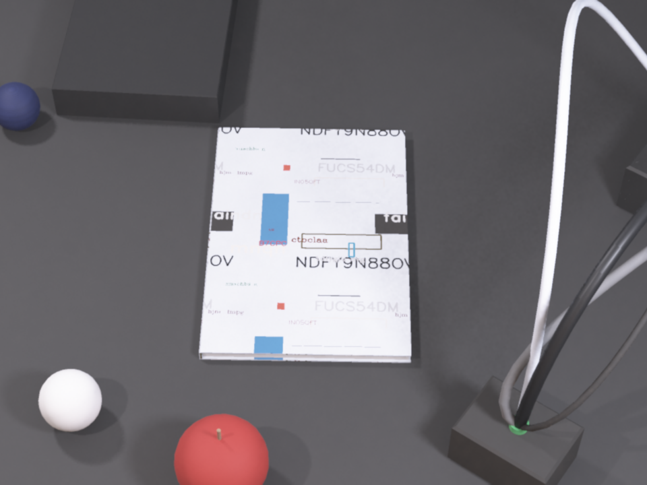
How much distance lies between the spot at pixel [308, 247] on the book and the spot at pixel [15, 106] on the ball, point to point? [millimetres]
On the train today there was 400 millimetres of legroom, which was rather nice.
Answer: ~268 millimetres
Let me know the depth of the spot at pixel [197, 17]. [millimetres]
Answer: 1200 millimetres or so.
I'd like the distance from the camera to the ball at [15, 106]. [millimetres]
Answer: It's 1129 millimetres away.
